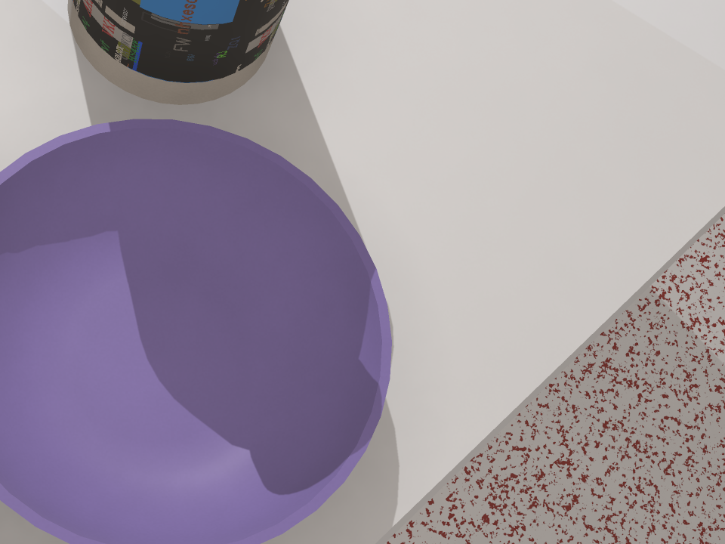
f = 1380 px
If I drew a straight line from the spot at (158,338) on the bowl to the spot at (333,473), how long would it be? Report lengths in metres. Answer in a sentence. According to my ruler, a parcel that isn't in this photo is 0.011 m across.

The spot at (158,338) on the bowl and the spot at (333,473) are 0.07 m apart.

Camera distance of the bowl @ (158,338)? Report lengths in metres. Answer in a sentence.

Seen from the camera, the bowl @ (158,338) lies at a depth of 0.412 m.

